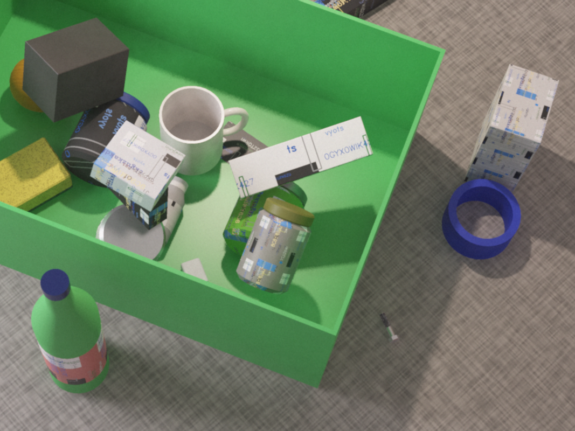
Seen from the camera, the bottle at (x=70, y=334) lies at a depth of 136cm.
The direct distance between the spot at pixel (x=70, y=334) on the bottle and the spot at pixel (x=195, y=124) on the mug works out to 44cm.
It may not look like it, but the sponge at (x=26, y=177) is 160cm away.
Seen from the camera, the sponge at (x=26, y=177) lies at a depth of 160cm.
